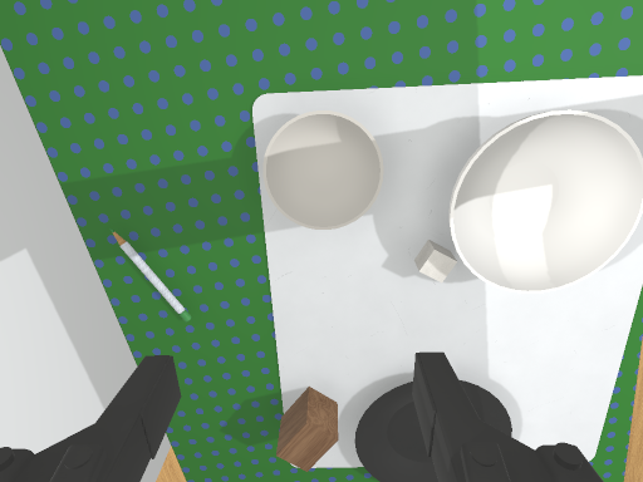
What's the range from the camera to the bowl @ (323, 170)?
0.391 metres
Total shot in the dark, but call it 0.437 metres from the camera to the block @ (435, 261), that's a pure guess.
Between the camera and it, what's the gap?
0.399 metres
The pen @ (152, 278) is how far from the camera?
0.435 metres
